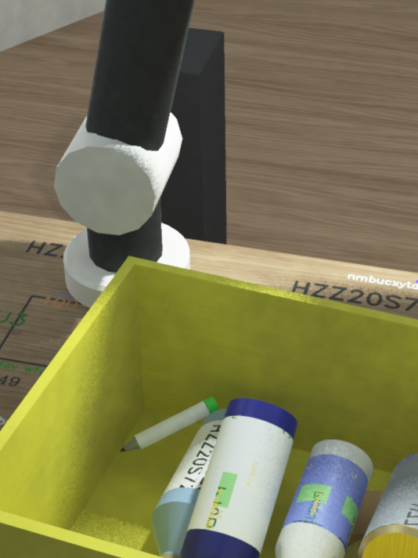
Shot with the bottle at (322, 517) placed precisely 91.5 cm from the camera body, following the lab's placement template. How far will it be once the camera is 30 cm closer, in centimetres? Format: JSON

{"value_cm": 61.5}

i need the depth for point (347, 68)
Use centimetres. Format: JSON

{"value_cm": 353}

